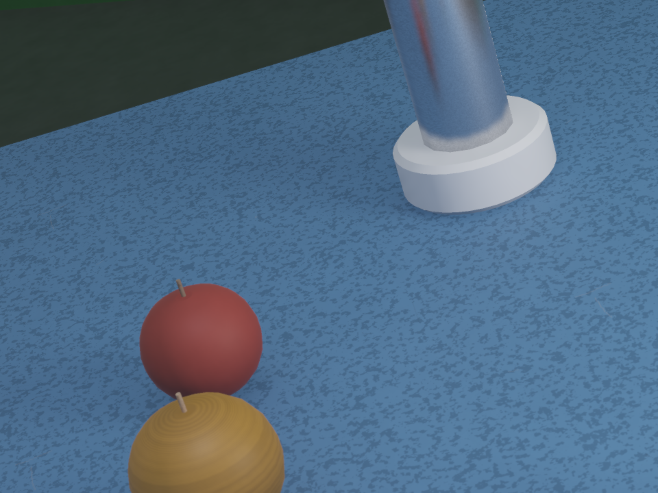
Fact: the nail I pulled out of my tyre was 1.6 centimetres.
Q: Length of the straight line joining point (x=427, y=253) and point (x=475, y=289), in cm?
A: 6.1 centimetres
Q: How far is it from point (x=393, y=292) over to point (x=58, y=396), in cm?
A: 20.4 centimetres
